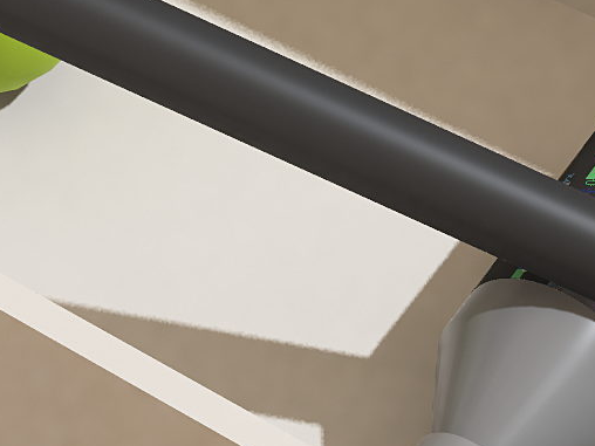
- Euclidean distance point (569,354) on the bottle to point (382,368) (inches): 3
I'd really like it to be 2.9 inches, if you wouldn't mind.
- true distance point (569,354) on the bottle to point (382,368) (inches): 3
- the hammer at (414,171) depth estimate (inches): 23.3
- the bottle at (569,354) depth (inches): 23.7
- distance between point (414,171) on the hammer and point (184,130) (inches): 5.6
